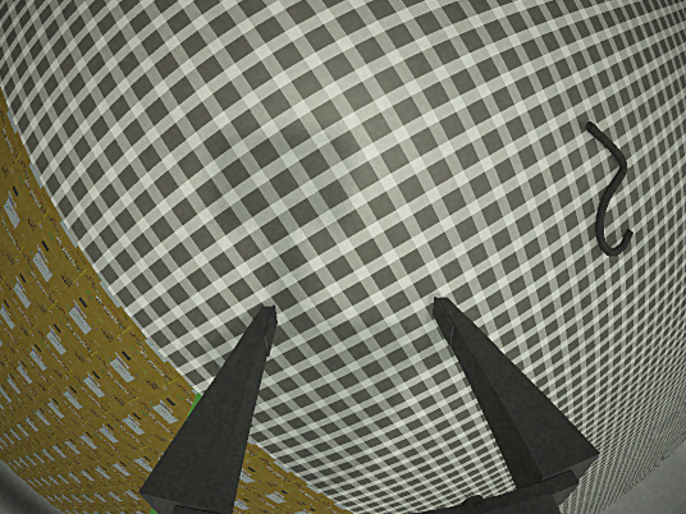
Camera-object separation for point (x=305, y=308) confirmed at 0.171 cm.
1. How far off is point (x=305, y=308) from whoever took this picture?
That 0.171 cm doesn't fit this picture. I'd estimate 0.171 m.
